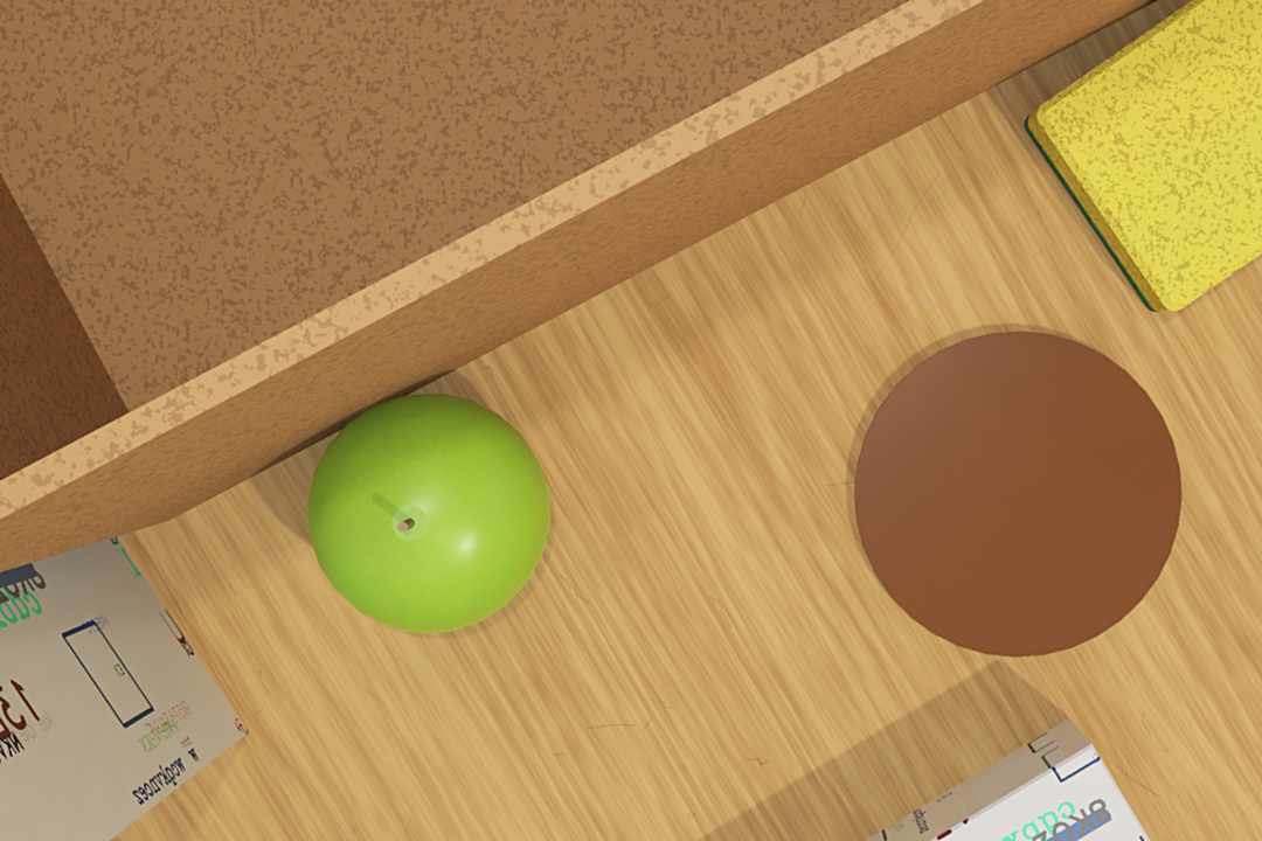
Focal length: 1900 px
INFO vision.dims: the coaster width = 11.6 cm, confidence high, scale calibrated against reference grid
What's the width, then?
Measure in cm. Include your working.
Real size = 11.6 cm (as stated)
No estimate is needed, so the answer is 11.6 cm.
